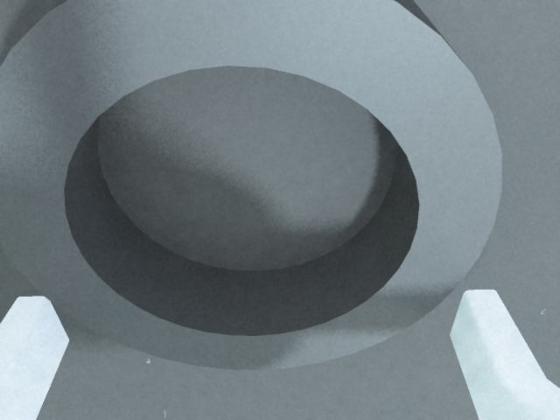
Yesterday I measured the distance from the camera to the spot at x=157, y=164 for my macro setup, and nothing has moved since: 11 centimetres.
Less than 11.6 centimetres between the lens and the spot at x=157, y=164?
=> Yes
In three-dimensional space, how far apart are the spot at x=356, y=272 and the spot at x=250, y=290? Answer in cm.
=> 3 centimetres
